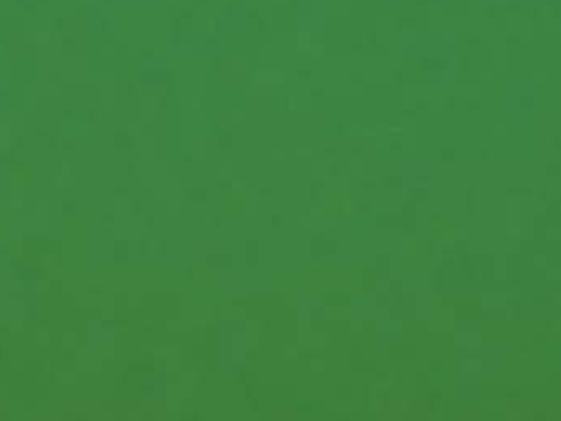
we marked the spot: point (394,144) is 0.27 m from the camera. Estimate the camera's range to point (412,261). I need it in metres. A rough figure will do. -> 0.27 m.
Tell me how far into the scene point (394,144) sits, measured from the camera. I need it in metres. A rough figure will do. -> 0.27 m.
